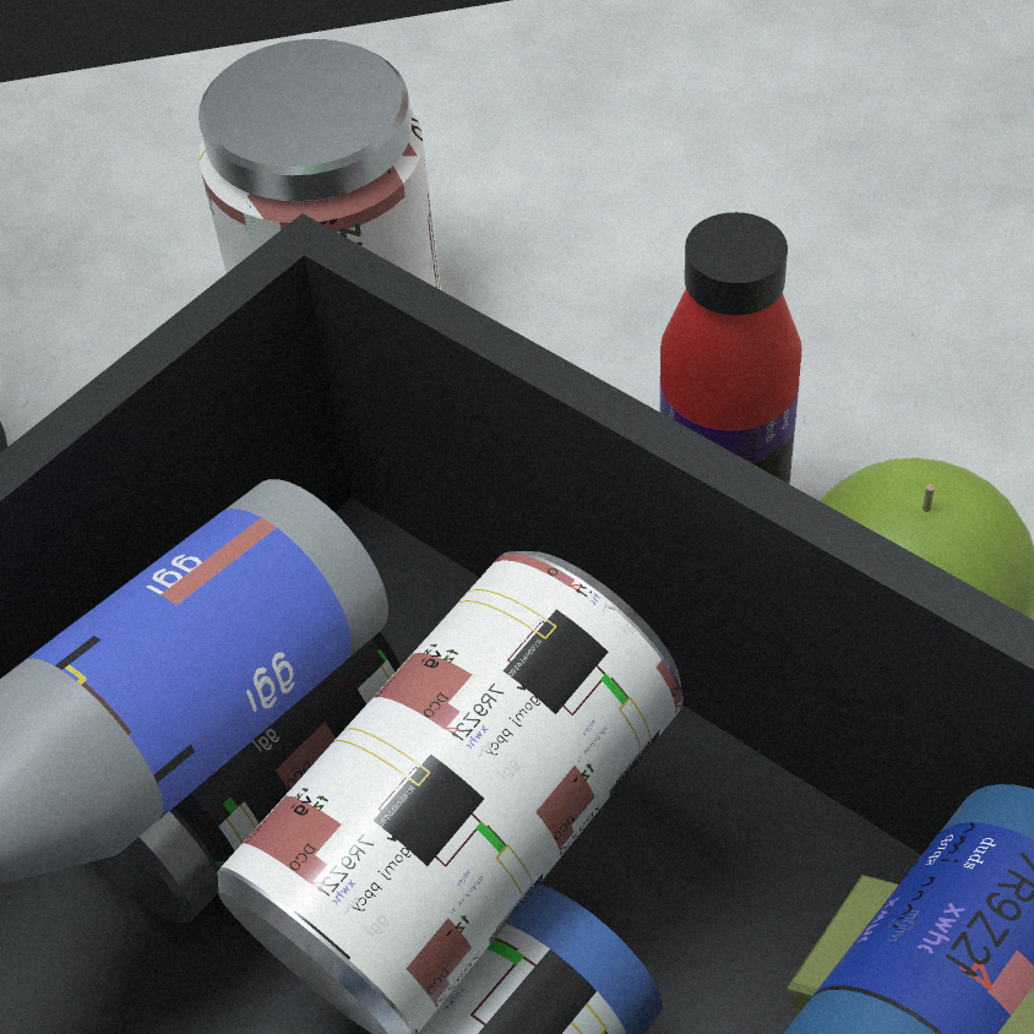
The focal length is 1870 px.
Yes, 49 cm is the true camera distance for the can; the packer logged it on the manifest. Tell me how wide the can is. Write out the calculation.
Depth = 49.0 cm, as given
Endpoints: (365, 706), (552, 866)
Size in the image = √((552 − 365)² + (866 − 706)²) = 246 px
Real size = depth × size in the image ÷ focal length = 49.0 × 246 ÷ 1870 = 6.4 cm
